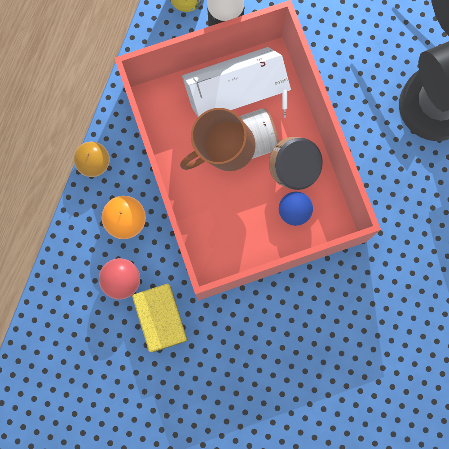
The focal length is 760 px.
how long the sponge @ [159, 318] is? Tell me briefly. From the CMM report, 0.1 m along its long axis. According to the information above, 0.1 m.
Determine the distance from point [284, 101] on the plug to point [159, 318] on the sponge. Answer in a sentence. I get 0.4 m.
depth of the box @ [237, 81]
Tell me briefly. 1.3 m.
